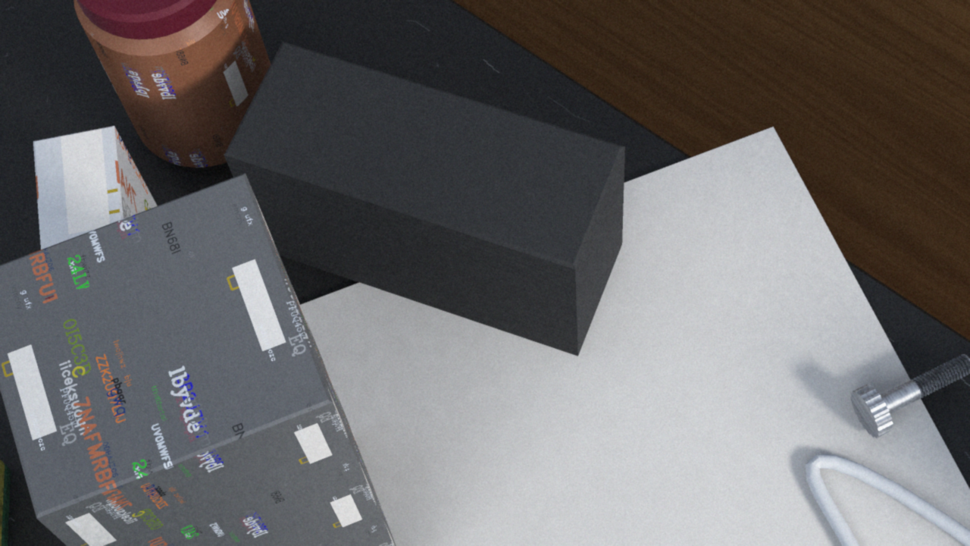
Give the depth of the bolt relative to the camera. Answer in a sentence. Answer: The bolt has a depth from the camera of 59.8 cm.
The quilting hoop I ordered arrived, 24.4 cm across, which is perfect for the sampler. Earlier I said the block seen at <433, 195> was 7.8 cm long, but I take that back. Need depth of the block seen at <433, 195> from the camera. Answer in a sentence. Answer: The distance from the camera to the block seen at <433, 195> is 56.9 cm.
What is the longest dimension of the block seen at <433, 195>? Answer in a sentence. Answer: The overall length of the block seen at <433, 195> works out to 15.2 cm.
